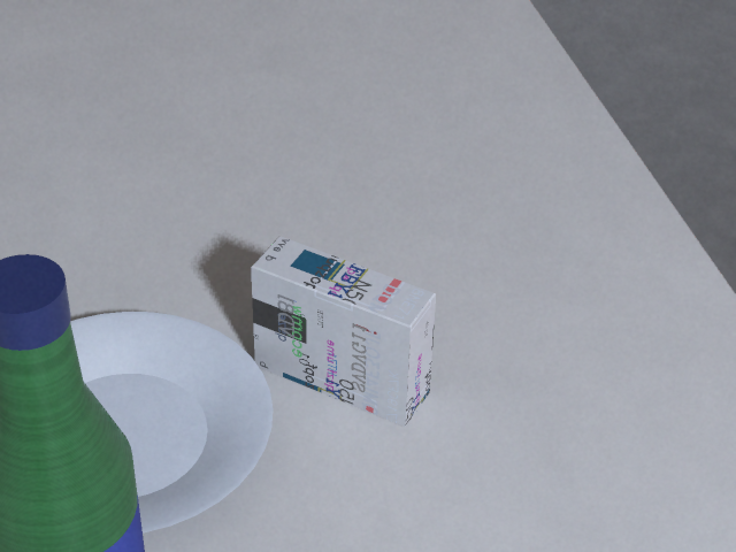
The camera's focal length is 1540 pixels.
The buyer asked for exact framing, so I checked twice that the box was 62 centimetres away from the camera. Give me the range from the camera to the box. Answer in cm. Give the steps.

Distance from the camera = 62.0 cm (from the question)
No estimate is needed, so the answer is 62.0 cm.
